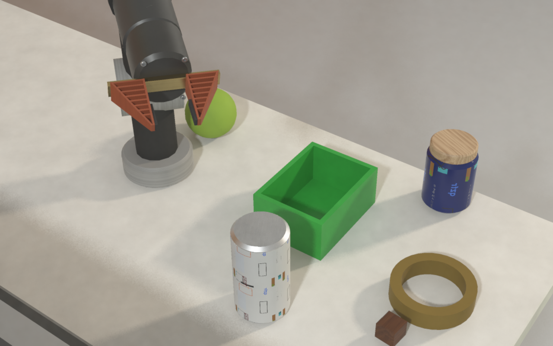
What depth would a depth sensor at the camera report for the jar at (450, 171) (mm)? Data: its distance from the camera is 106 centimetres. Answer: 1060 millimetres
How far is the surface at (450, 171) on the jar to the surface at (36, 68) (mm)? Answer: 746 millimetres
